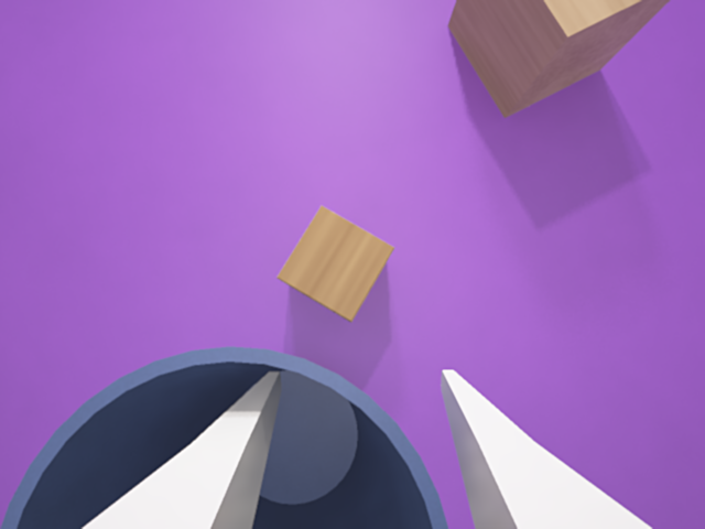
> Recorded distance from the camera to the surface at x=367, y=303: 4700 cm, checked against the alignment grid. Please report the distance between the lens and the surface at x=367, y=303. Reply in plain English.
I think there's been a mix-up: it looks like 18.7 cm, not 4700 cm.
